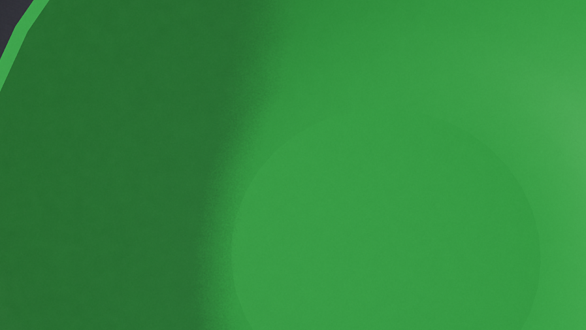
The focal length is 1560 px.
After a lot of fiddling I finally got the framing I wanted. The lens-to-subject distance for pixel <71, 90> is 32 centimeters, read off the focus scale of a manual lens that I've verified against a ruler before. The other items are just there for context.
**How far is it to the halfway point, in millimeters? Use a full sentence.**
That comes to 160 mm.

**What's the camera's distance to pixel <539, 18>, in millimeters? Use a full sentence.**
The camera is separated from pixel <539, 18> by 337 mm.

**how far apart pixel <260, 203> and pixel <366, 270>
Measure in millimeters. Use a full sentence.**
The distance from pixel <260, 203> to pixel <366, 270> is 27 mm.

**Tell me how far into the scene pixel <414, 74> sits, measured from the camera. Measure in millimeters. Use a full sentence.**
The depth of pixel <414, 74> is 345 mm.

